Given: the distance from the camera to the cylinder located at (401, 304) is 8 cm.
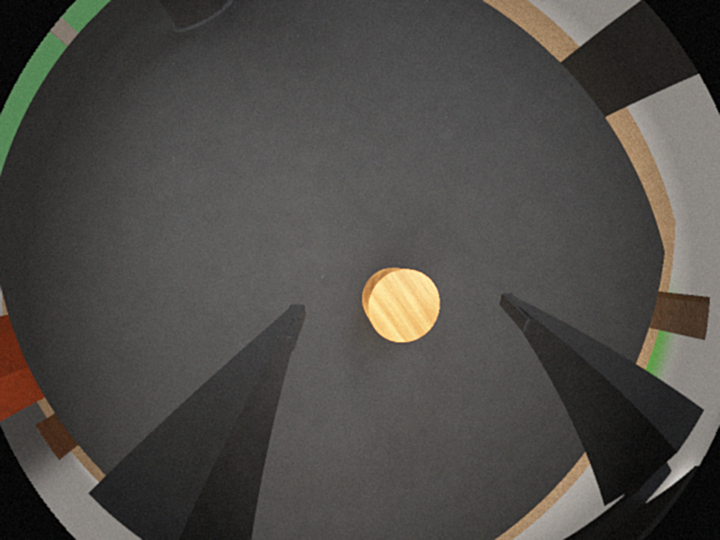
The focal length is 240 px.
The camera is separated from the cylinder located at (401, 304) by 8 cm.
